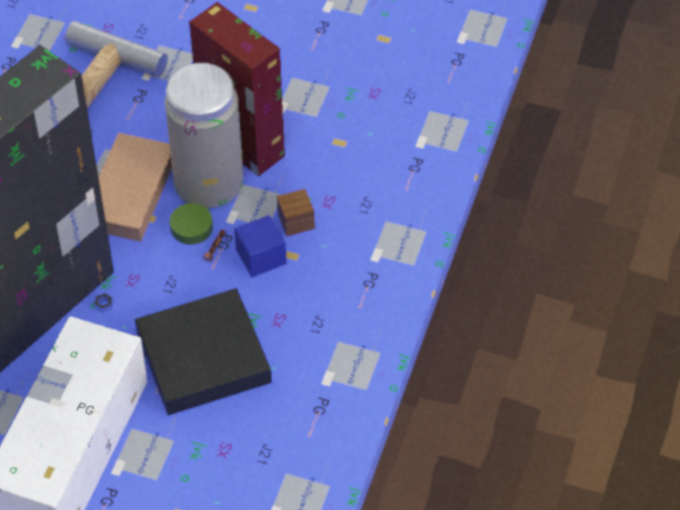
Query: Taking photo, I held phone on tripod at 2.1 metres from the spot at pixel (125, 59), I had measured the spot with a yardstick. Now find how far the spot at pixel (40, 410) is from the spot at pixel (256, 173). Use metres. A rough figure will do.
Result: 0.4
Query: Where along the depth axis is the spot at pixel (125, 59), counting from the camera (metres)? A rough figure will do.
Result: 2.1
